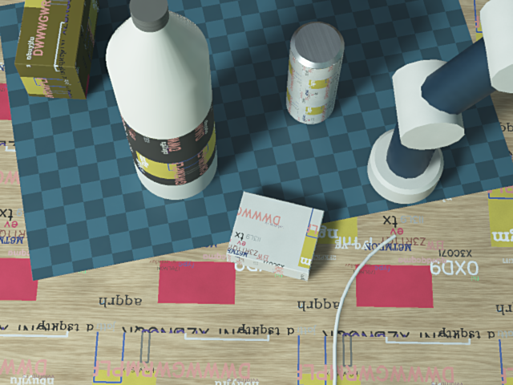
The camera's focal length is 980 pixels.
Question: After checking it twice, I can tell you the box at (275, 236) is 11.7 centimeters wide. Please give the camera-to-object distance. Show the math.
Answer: True size = 11.7 cm, as given
Opposite edges: (234, 225), (315, 245)
Apparent size = √((315 − 234)² + (245 − 225)²) = 83 px
Depth = focal length × true size ÷ apparent size = 980 × 11.7 ÷ 83 = 138.1 cm
